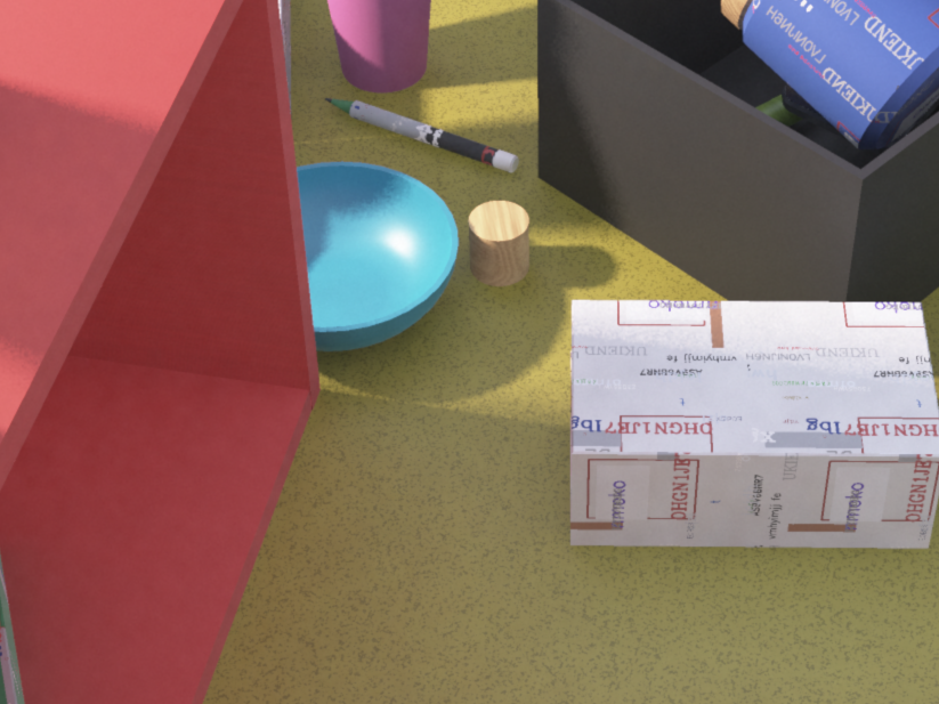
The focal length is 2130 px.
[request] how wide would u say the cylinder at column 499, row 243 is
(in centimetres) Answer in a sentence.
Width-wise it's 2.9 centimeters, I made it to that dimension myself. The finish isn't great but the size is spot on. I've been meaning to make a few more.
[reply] The answer is 2.9 centimeters.
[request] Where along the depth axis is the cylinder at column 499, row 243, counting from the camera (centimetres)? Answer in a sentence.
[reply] It's 103.7 centimeters away.
